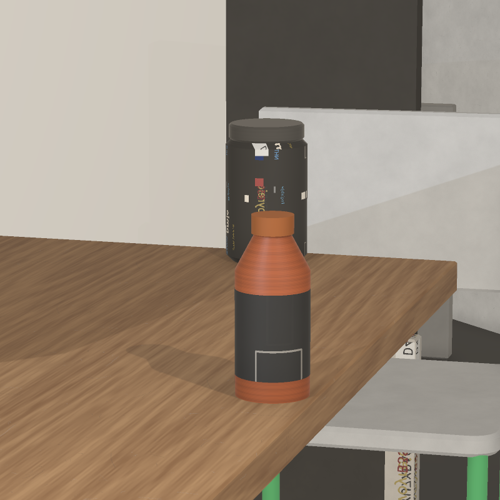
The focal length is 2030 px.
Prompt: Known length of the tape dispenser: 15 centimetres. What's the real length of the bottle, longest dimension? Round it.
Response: roughly 13 centimetres

